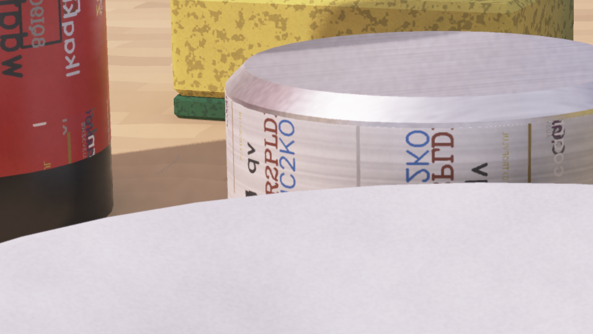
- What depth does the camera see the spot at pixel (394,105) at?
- 34.9 cm
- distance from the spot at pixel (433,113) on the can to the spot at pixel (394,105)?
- 0.7 cm
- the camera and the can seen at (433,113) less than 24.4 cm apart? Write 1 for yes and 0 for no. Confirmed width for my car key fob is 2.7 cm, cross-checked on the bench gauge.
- 0
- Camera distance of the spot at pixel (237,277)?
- 31.5 cm
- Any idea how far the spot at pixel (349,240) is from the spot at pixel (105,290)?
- 4.7 cm
